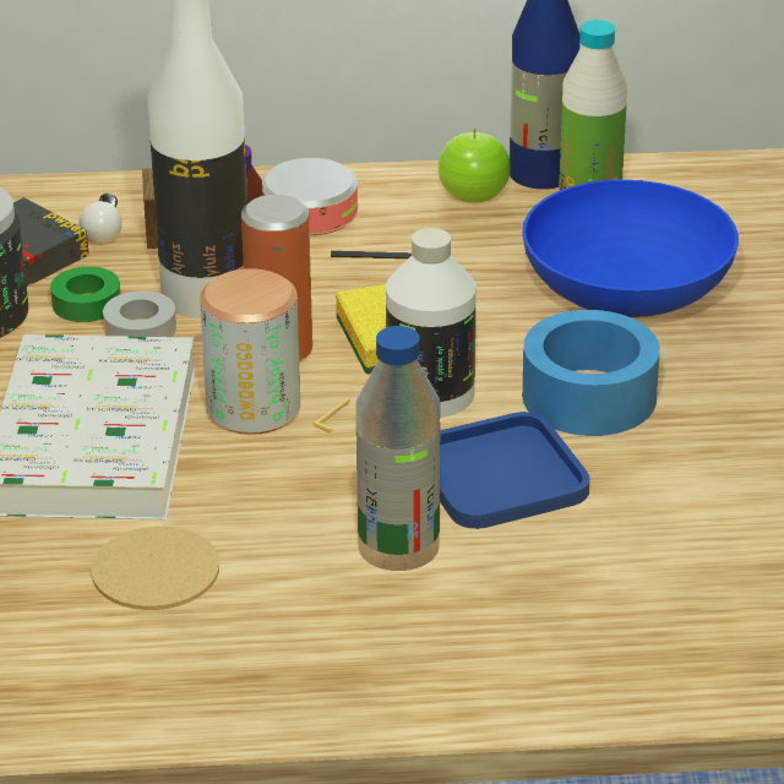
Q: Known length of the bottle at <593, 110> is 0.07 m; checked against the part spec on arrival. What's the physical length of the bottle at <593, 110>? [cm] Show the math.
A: Physical size = 7.0 cm (given)
No estimate is needed, so the answer is 7.0 cm.
